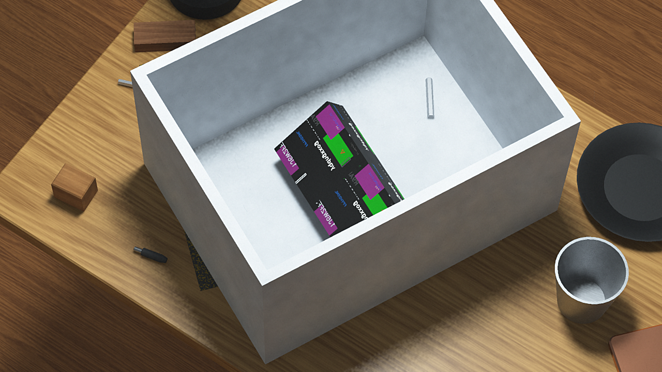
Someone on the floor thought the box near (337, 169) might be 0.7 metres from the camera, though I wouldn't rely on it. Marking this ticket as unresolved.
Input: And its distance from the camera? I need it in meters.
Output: Depth: 2.3 metres.
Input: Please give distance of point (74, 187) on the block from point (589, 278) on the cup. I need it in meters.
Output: Approximately 0.6 metres.
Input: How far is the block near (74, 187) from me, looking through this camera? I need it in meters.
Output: Roughly 2.3 metres from the viewpoint.
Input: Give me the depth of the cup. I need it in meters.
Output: Looks like 2.3 metres.
